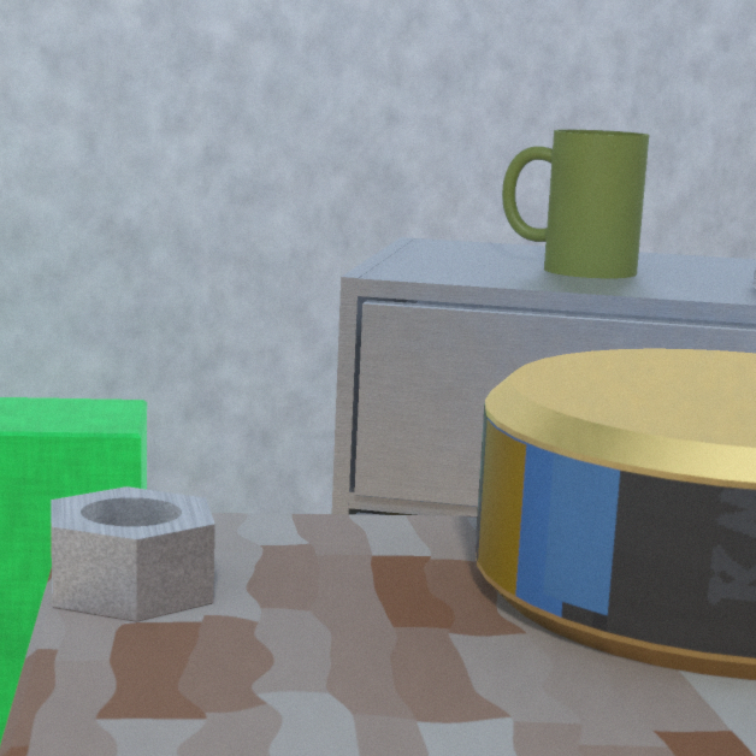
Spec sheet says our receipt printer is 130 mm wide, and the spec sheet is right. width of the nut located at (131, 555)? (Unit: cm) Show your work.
Distance ≈ 24.9 cm
Opposite edges: (52, 554), (213, 554)
Apparent span = 213 − 52 = 161 px
Focal length ≈ 1580 px
Physical span = distance × apparent span ÷ focal length = 24.9 × 161 ÷ 1580 = 2.5 cm
